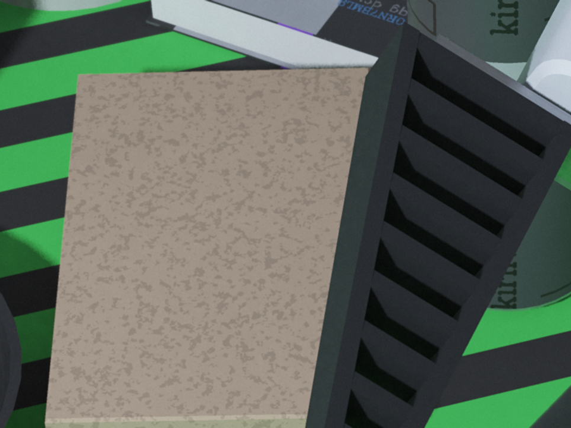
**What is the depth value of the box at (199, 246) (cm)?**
85 centimeters or so.

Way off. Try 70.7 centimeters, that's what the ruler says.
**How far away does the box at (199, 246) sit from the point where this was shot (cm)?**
It's 70.7 centimeters, as stated.

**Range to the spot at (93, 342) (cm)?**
68.8 centimeters.

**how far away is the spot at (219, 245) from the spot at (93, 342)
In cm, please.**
I get 3.9 centimeters.

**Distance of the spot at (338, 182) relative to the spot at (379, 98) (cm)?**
I get 25.6 centimeters.

